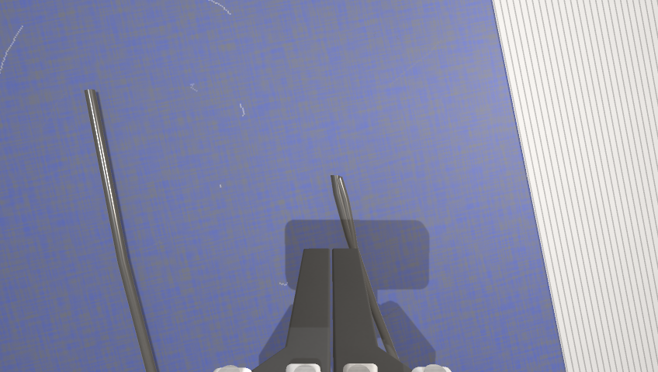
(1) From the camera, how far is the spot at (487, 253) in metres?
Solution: 0.229
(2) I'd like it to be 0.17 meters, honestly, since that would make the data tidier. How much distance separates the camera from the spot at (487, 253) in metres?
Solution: 0.229
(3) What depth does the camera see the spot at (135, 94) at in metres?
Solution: 0.21
